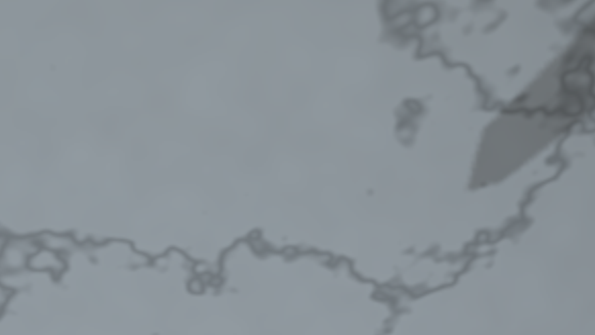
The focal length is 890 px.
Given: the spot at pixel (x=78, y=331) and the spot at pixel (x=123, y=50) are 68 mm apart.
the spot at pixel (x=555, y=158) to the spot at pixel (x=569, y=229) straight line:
20 mm
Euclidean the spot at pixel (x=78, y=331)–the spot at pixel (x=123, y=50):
68 mm
